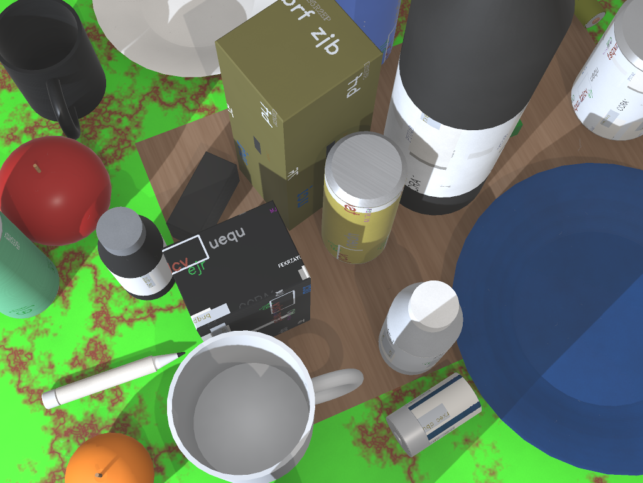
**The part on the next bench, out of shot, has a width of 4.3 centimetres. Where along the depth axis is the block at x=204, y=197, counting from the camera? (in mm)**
623

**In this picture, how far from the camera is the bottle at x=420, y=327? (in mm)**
513

